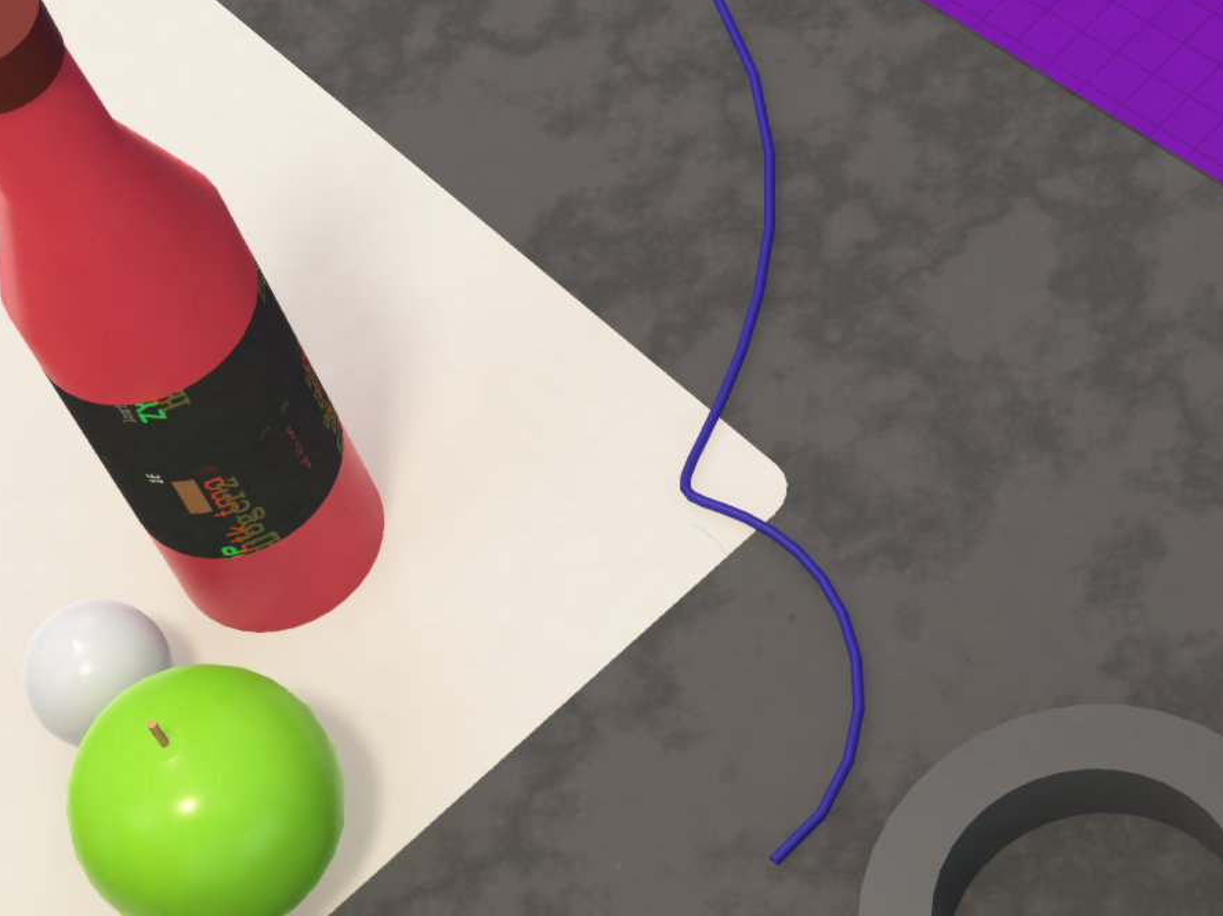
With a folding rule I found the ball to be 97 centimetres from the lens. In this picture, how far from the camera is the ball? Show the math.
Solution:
Depth ≈ 97.0 cm (as stated)
So the depth is 97.0 cm.
